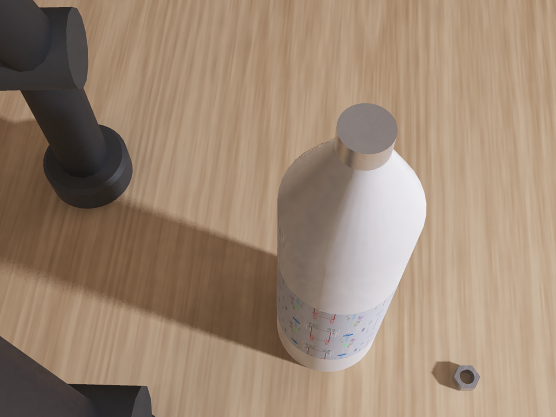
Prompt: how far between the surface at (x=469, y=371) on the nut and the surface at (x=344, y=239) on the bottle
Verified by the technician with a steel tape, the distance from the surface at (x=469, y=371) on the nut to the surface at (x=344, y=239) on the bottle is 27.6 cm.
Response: 27.6 cm

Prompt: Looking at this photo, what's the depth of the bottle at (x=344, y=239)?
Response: around 38 cm

